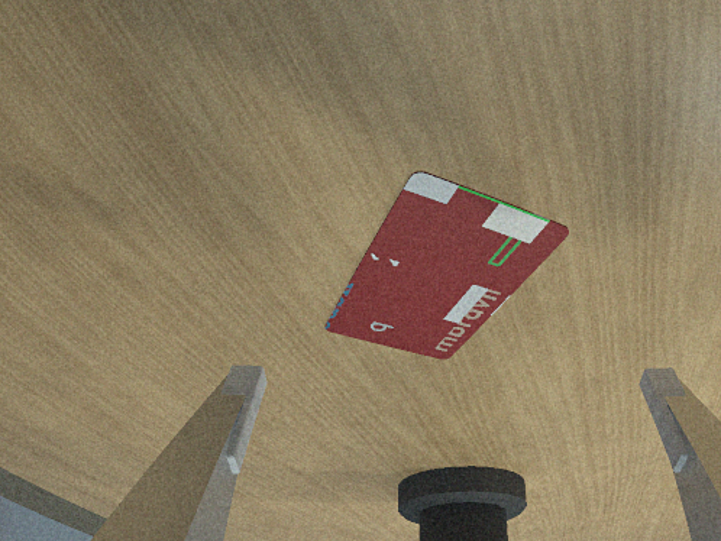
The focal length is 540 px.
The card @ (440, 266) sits 17.6 centimeters from the camera.
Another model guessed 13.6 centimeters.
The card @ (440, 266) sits 17.6 centimeters from the camera.
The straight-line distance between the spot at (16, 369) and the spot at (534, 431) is 29.4 centimeters.
